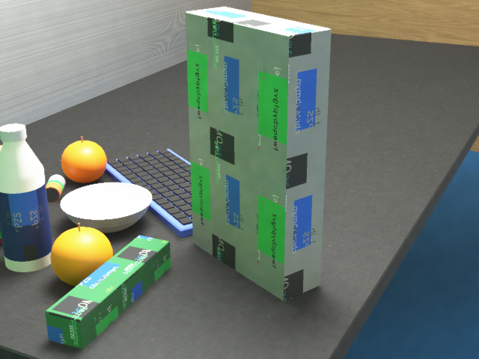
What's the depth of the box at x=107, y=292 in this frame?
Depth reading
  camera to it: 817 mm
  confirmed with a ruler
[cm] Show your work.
Depth = 81.7 cm (as stated)
Answer: 81.7 cm
